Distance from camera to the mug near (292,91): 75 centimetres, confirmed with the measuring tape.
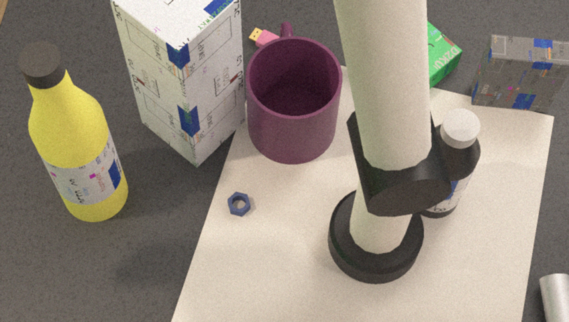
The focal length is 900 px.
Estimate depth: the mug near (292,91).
75 centimetres.
